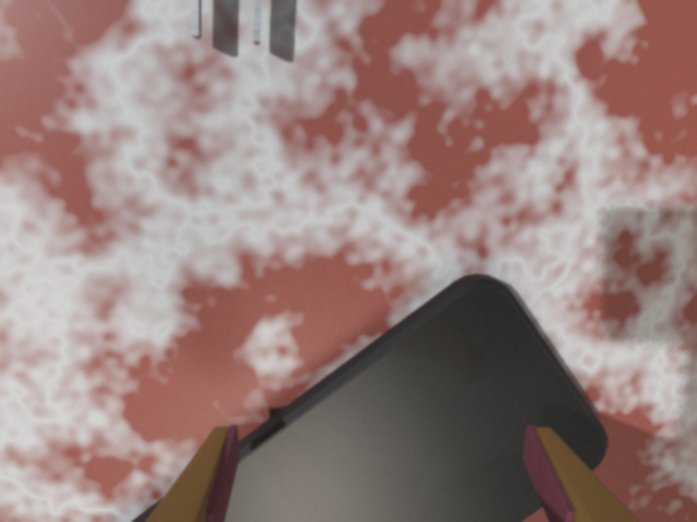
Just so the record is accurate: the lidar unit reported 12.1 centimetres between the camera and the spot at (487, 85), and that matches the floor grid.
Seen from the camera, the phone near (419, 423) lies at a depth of 13.3 centimetres.
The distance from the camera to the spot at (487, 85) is 12.1 centimetres.
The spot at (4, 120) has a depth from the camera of 10.9 centimetres.
